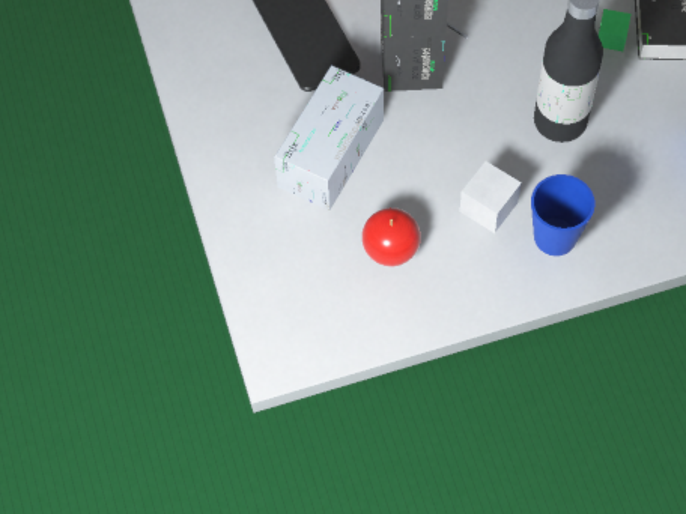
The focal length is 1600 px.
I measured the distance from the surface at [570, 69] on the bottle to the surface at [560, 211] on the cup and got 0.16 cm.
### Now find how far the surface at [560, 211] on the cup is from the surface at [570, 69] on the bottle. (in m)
That 0.16 cm doesn't fit this picture. I'd estimate 0.16 metres.

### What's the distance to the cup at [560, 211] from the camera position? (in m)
About 1.69 metres.

